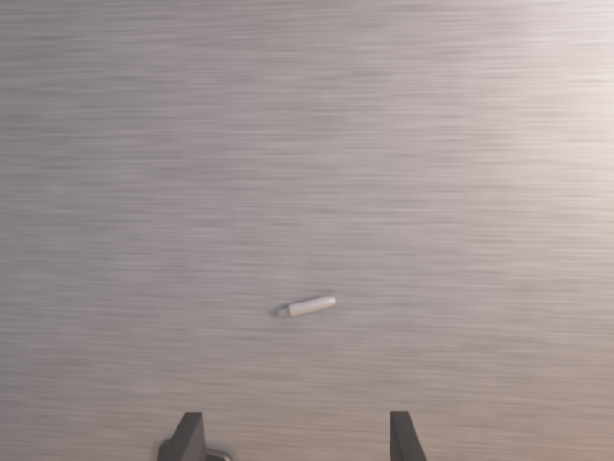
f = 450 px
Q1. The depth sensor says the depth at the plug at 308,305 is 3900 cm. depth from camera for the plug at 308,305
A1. I think there's been a mix-up: it looks like 40 cm, not 3900 cm.

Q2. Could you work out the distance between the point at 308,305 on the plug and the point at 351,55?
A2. 21.7 cm

